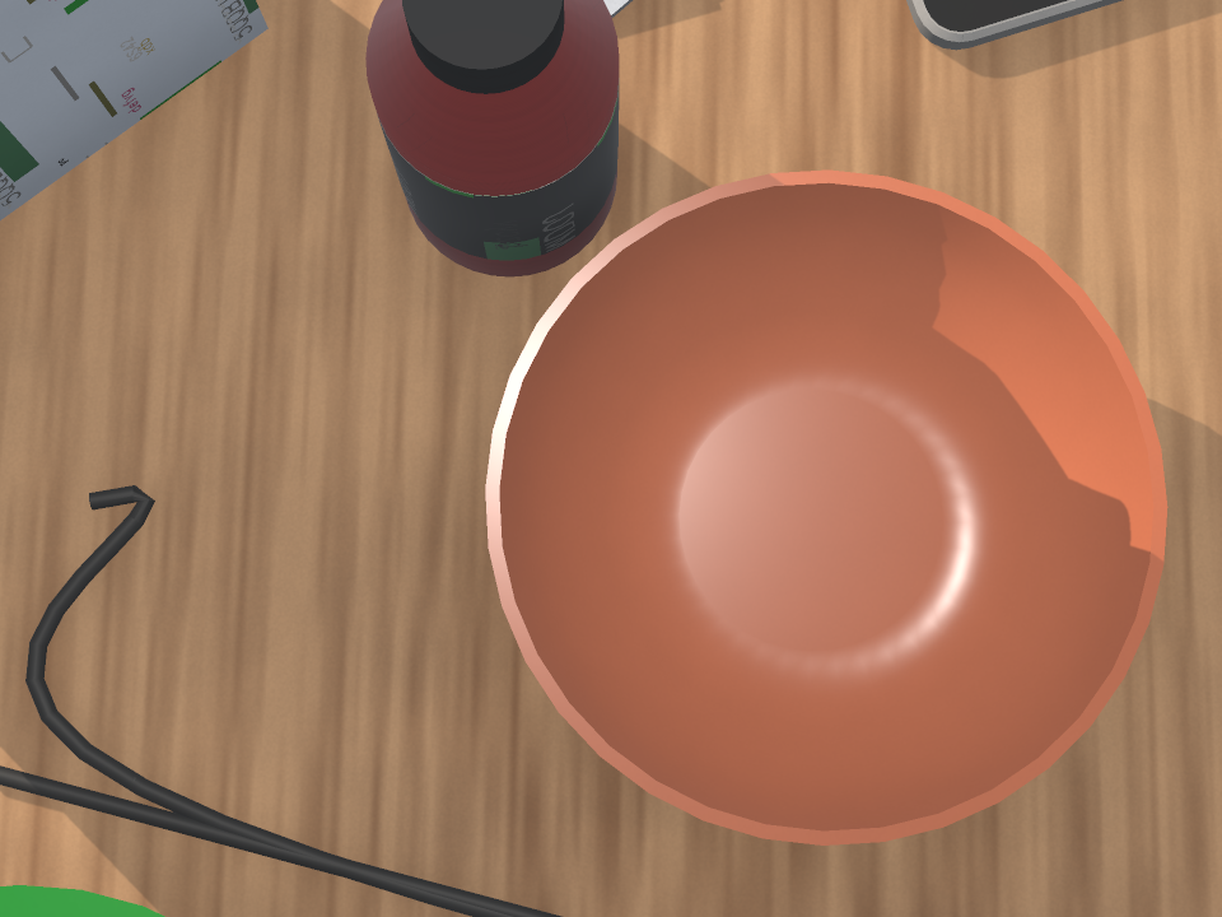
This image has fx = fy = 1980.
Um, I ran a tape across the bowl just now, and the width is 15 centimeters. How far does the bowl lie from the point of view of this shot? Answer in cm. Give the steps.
Real size ~ 15.0 cm (your figure)
Edges: (520, 354), (1132, 660)
Size in the image = sqrt((1132 - 520)**2 + (660 - 354)**2) = 684 px
Depth = focal length * real size / size in the image = 1980 * 15.0 / 684 = 43.4 cm
